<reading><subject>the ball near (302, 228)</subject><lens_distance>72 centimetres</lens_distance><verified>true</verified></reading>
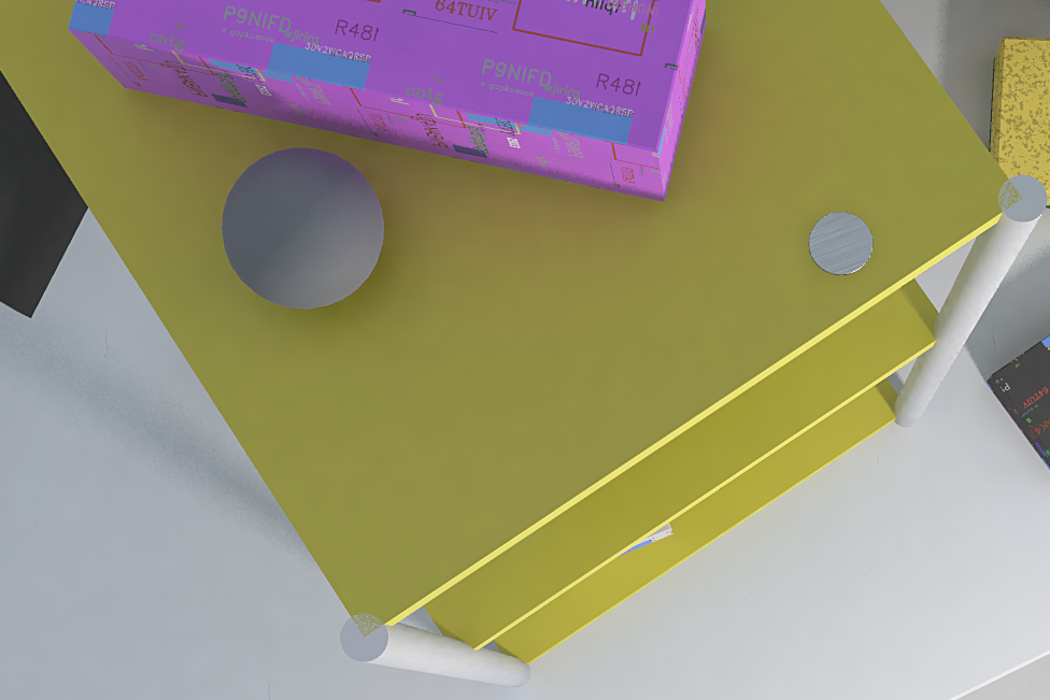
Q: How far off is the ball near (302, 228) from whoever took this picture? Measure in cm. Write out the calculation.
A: Depth ≈ 72.0 cm (as stated)
There's nothing to calculate: the depth is 72.0 cm.
